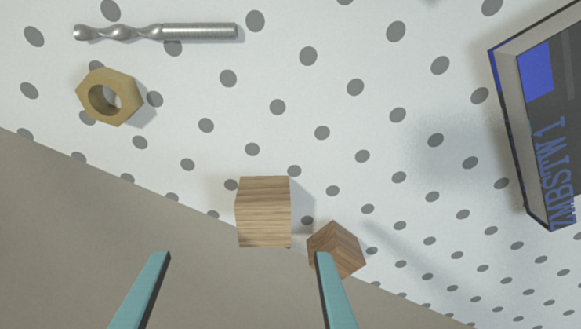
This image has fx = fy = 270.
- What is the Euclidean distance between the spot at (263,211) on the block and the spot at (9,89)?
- Roughly 15.9 cm.
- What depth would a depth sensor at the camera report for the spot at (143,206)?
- Roughly 107 cm.
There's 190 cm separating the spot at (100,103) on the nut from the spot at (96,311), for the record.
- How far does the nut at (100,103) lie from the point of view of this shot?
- Roughly 14.5 cm.
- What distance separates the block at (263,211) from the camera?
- Roughly 15.4 cm.
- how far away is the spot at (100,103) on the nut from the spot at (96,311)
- 190 cm.
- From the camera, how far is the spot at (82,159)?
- Roughly 16.8 cm.
